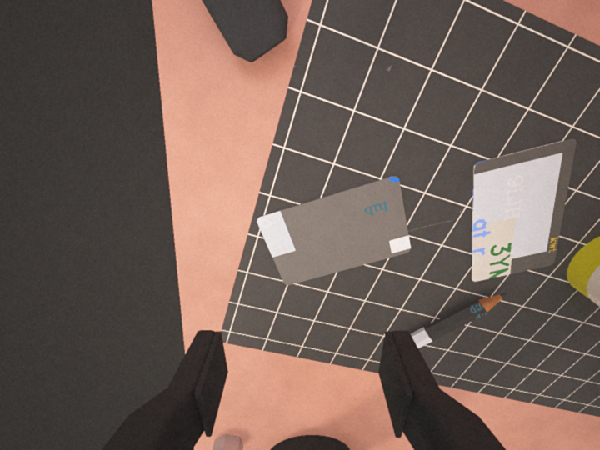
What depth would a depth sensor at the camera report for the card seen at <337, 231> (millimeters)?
Roughly 175 millimetres.
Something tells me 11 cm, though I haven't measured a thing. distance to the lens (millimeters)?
Roughly 175 millimetres.
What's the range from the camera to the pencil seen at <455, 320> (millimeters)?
Roughly 201 millimetres.
